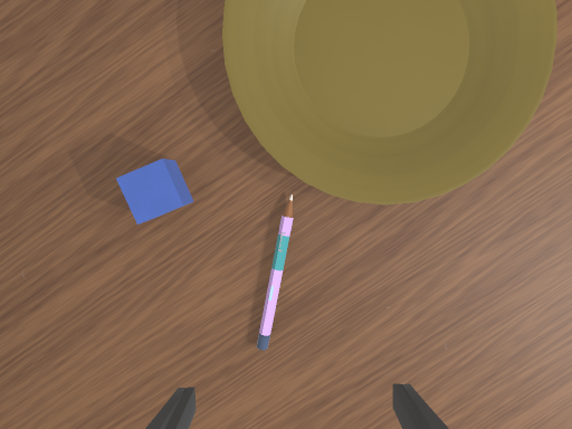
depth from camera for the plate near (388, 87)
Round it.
25 centimeters.
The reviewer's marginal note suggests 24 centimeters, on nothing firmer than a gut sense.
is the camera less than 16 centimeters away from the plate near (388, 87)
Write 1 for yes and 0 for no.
0
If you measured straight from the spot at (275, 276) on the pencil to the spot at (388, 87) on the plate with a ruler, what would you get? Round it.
14 centimeters.
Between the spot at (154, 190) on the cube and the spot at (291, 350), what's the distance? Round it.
14 centimeters.
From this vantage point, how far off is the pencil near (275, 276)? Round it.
26 centimeters.
